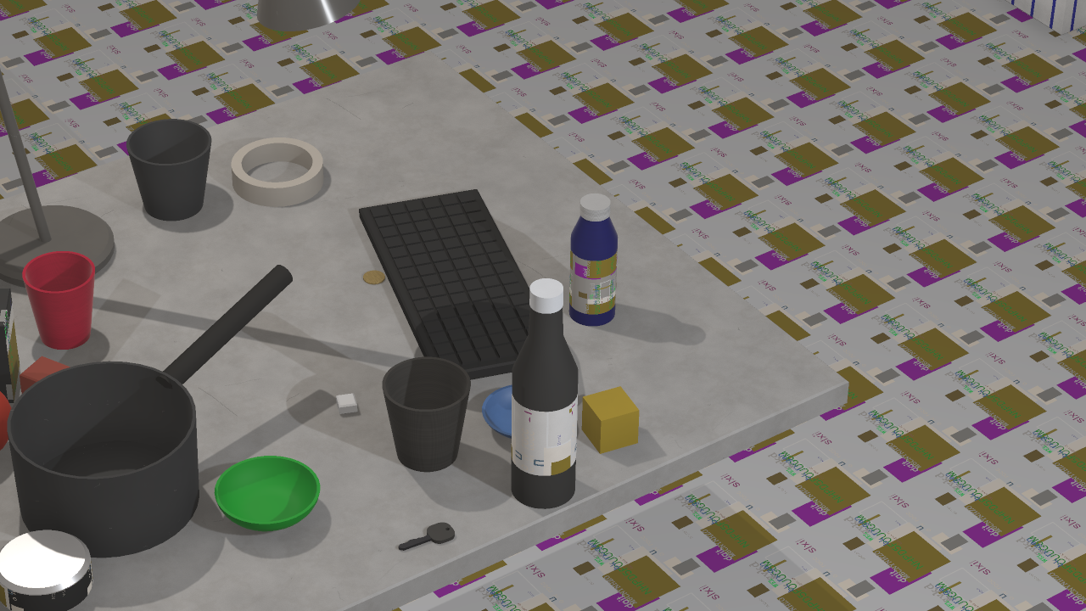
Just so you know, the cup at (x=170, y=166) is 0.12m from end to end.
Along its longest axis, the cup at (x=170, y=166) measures 0.12m.
